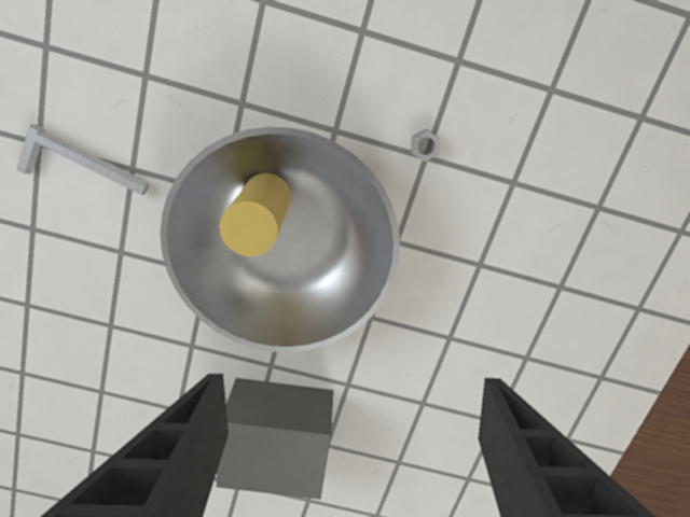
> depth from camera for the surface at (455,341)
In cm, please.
roughly 30.1 centimetres
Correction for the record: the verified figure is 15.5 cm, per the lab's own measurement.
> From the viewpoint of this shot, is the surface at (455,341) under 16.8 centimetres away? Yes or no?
yes
